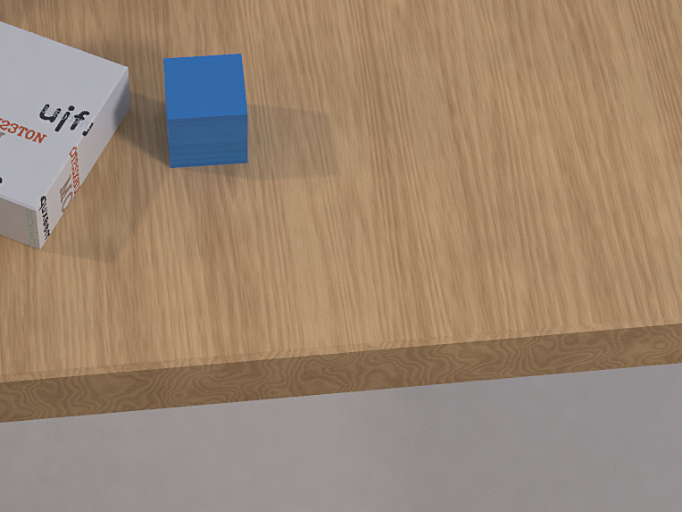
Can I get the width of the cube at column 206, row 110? 2.9 cm
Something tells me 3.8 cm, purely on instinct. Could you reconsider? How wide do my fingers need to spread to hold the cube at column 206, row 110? 2.9 cm
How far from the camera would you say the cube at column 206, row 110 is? 89.4 cm
